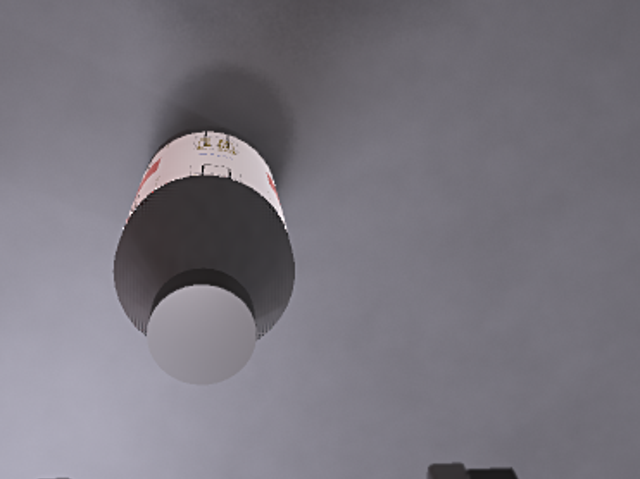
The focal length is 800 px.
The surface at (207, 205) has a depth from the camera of 25 centimetres.
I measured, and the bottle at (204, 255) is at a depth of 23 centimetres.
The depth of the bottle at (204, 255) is 23 centimetres.
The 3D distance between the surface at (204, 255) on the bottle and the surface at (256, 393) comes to 18 centimetres.
